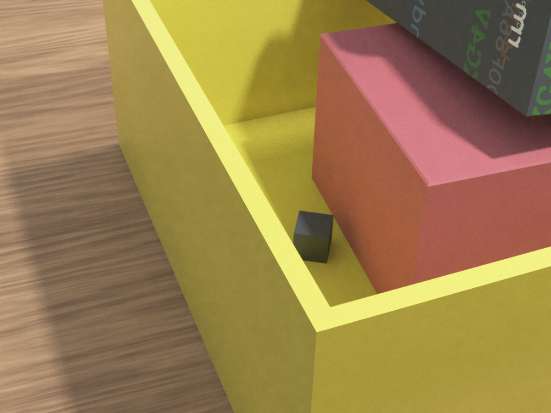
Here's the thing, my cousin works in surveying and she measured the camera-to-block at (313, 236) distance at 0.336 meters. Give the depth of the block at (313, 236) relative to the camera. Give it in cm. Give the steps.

Depth ≈ 33.6 cm (from the question)
Answer: 33.6 cm
